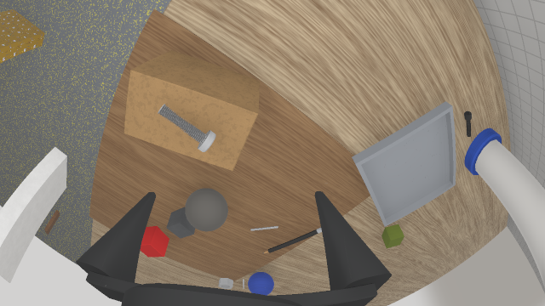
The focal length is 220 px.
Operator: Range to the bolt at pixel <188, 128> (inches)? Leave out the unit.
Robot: 5.4
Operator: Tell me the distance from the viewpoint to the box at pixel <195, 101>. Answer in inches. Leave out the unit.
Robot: 5.4
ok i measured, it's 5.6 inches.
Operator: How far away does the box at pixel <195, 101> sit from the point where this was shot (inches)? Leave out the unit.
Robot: 5.6
